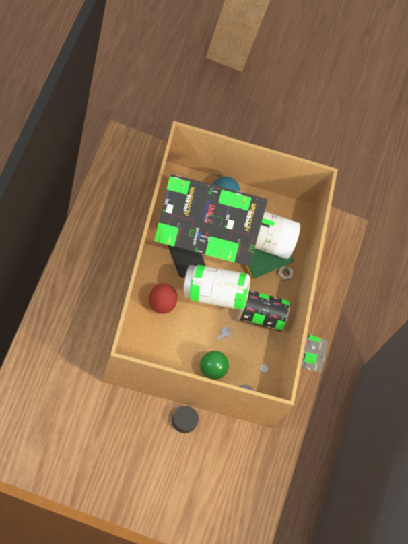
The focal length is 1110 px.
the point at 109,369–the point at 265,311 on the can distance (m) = 0.4
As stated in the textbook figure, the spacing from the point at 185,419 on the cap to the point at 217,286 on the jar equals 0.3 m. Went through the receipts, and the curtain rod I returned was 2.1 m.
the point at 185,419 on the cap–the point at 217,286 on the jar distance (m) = 0.3
